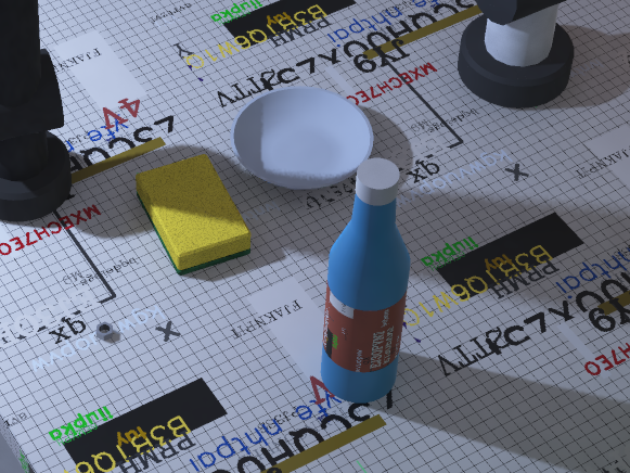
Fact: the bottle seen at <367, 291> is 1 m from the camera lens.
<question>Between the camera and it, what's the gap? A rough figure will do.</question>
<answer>Depth: 1 m.</answer>
